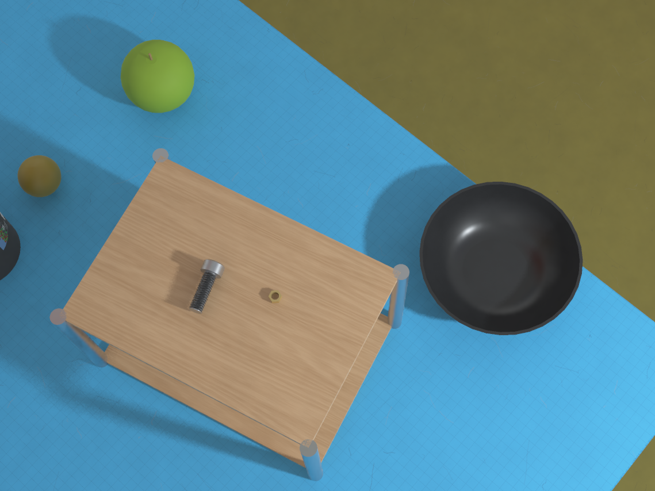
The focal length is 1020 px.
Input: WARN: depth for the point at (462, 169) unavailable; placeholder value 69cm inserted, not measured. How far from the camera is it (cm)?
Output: 179.7cm or so.
